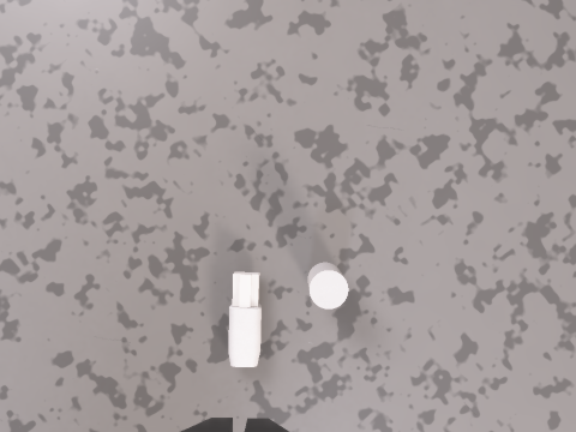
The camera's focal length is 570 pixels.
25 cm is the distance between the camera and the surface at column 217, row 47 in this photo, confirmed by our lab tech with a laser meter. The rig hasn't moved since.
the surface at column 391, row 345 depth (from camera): 25.3 cm
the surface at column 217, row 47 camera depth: 25 cm
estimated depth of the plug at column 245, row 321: 24.1 cm
